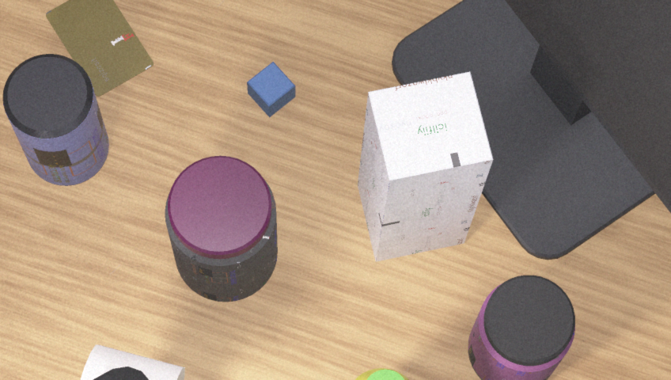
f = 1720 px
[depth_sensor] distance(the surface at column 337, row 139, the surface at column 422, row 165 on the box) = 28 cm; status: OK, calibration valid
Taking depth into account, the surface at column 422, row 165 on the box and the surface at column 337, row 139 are 28 cm apart.
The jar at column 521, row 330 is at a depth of 147 cm.
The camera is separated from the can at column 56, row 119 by 150 cm.
